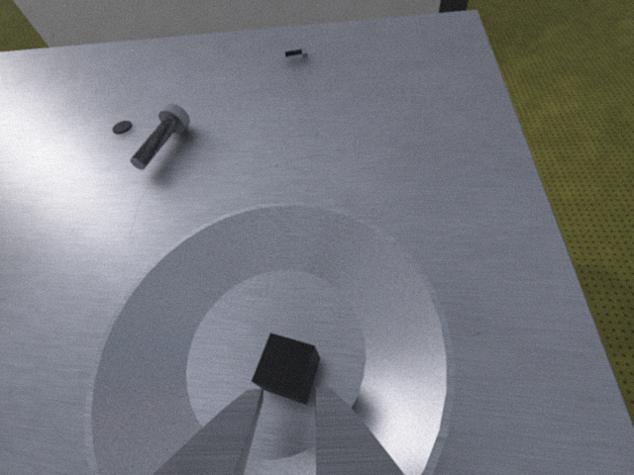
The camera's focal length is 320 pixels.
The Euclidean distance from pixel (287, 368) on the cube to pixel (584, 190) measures 146.6 cm.
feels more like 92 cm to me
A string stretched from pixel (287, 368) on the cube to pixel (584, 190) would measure 146.6 cm.
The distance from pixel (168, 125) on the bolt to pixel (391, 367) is 25.2 cm.
